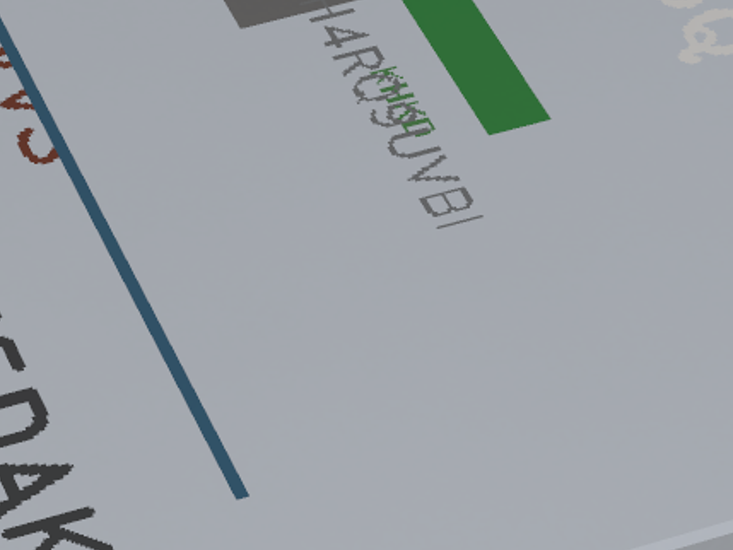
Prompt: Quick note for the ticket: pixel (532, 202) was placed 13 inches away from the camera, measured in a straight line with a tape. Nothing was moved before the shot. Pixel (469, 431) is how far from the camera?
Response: Approx. 12.2 inches

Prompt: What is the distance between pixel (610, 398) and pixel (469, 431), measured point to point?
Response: Approx. 0.5 inches

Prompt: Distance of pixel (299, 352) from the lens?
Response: Approx. 12.4 inches

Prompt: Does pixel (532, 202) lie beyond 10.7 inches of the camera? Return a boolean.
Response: True

